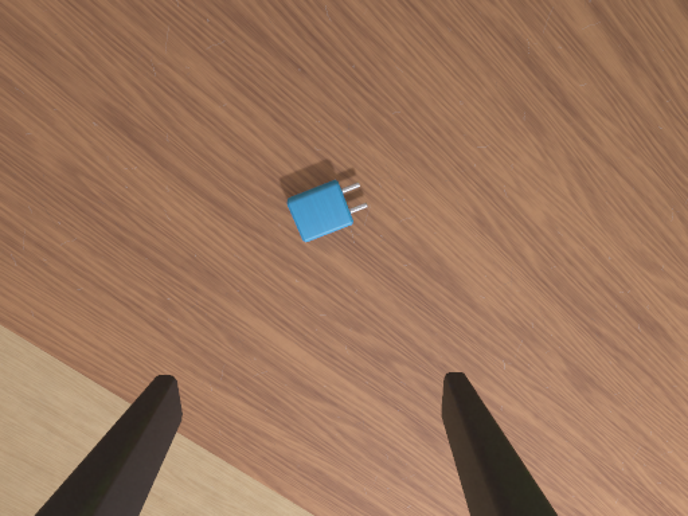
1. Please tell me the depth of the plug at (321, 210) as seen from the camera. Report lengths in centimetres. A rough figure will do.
The depth is 38 centimetres.
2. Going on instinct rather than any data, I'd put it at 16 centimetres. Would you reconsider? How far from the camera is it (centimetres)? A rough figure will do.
That's 38 centimetres.
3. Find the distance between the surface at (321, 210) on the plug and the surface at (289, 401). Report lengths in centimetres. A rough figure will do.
Roughly 21 centimetres.
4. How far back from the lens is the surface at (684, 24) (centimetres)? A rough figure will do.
It's 37 centimetres away.
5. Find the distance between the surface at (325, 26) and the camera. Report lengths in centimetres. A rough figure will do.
35 centimetres.
